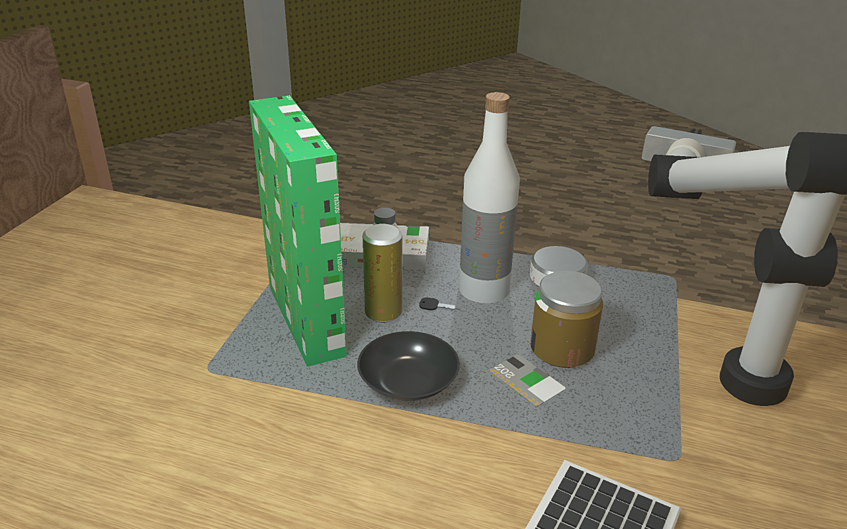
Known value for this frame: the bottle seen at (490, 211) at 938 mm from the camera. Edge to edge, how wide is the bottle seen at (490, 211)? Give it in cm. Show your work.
Distance from the camera ≈ 93.8 cm (from the question)
Edges: (463, 195), (518, 200)
Apparent span = √((518 − 463)² + (200 − 195)²) = 55 px
Focal length ≈ 780 px
Real span = distance from the camera × apparent span / focal length = 93.8 × 55 / 780 = 6.6 cm
